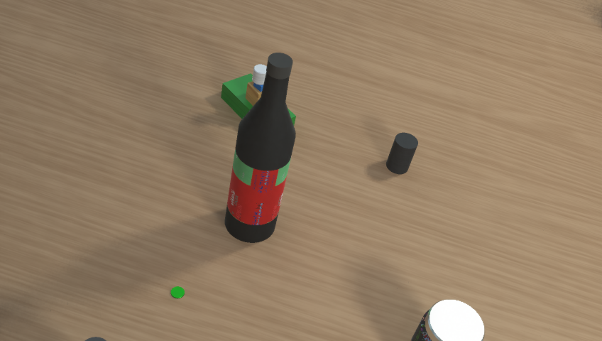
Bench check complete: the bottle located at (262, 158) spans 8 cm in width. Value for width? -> Using the given value, 8 cm.
